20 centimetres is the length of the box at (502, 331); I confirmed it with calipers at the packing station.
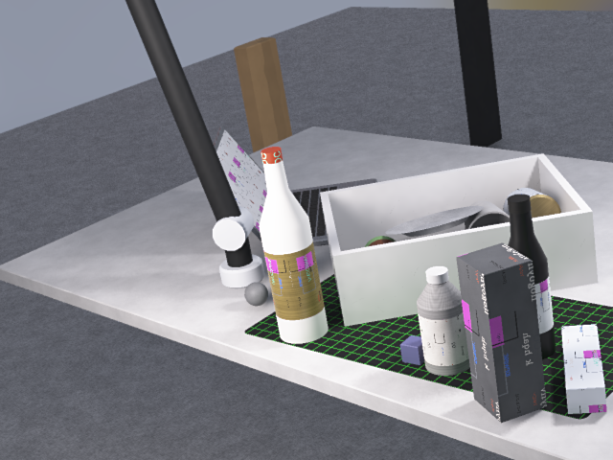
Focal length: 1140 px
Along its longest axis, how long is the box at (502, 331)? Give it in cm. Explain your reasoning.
True size: about 20.0 cm (given)
No estimate is needed, so the answer is 20.0 cm.
